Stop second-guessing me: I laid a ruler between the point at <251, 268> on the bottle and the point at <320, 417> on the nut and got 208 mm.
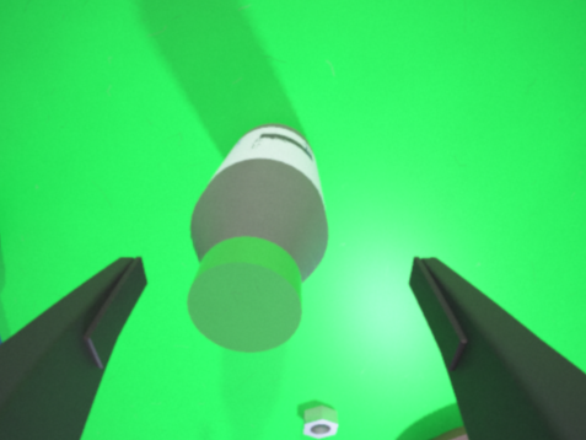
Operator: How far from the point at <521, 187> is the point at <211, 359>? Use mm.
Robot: around 210 mm
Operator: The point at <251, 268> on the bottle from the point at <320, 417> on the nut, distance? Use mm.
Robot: 208 mm
